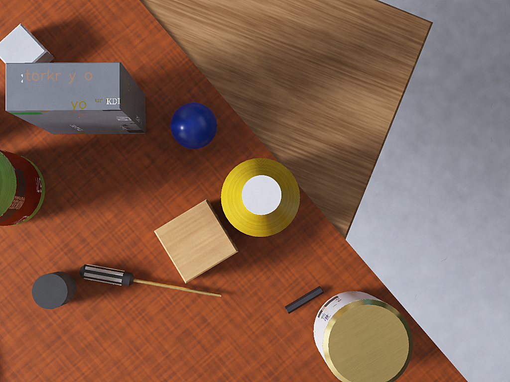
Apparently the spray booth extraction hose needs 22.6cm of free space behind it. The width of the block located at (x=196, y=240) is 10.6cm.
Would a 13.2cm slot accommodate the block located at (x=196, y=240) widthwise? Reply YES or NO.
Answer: YES
